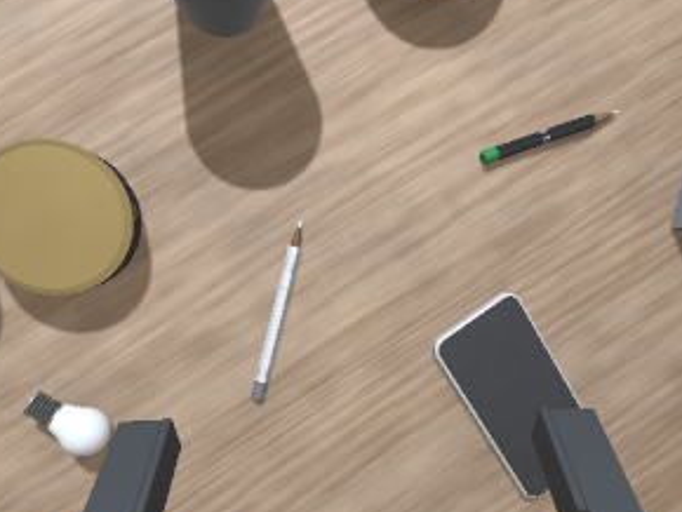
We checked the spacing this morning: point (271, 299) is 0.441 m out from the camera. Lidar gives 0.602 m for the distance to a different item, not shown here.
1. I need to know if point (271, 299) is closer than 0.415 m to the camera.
no
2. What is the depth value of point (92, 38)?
0.414 m
